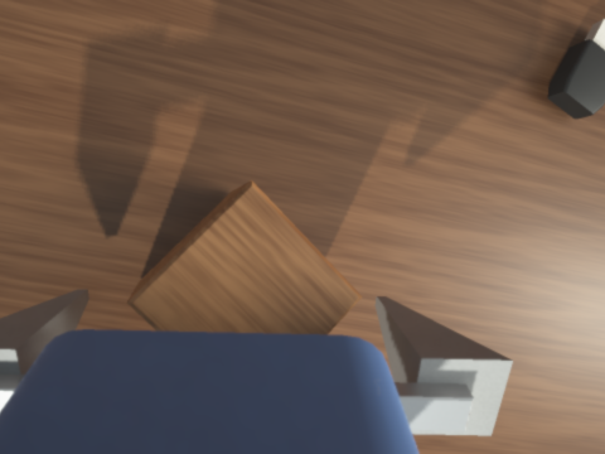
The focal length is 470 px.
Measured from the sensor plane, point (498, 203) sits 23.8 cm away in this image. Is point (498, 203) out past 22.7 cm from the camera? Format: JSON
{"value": true}
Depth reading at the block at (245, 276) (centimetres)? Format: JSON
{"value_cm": 14.8}
